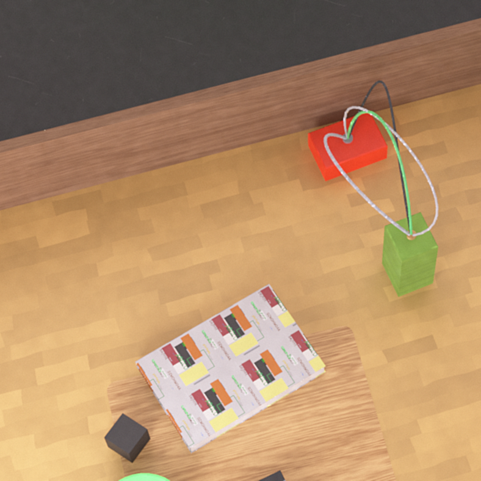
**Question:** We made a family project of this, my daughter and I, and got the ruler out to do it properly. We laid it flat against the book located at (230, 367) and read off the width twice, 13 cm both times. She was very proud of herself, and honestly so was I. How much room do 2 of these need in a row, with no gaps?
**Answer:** 26 cm

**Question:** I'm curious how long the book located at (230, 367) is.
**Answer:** 19 cm

